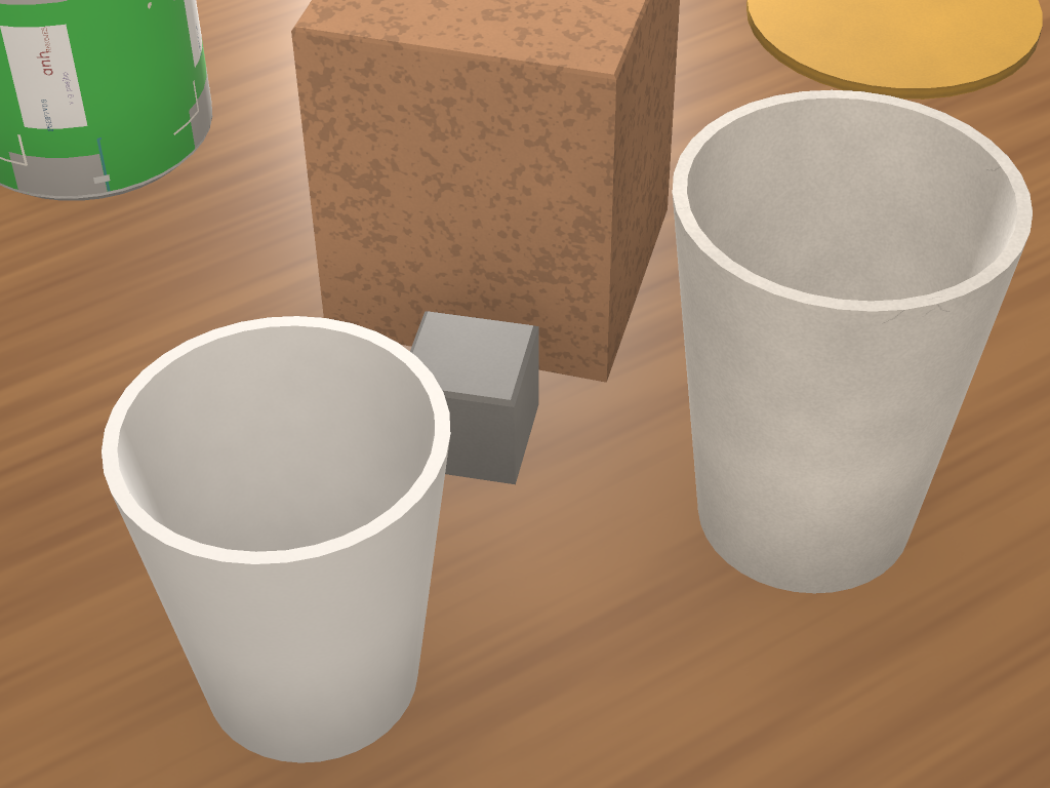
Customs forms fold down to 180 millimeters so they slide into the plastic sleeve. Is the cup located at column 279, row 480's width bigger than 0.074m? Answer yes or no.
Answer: no
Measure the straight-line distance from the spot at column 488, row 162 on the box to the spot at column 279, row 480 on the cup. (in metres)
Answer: ~0.093m
